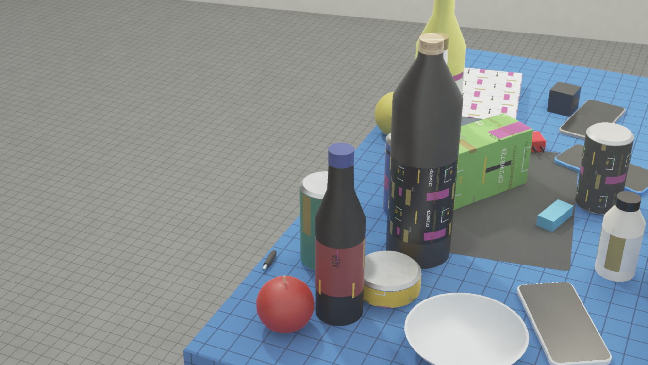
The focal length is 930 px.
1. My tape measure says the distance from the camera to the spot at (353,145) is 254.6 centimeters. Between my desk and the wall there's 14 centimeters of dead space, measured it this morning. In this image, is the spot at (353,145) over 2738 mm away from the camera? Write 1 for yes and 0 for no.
0
